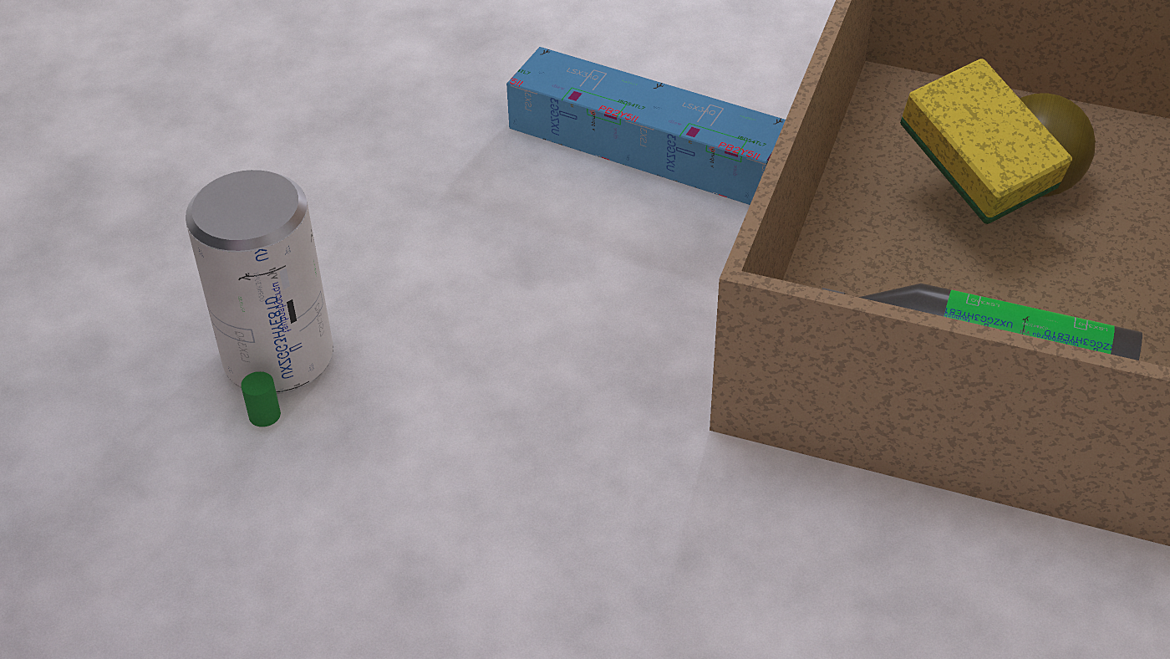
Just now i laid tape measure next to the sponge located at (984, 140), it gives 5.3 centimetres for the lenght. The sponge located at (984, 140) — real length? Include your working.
Actual size = 5.3 cm (your figure)
So the length is 5.3 cm.
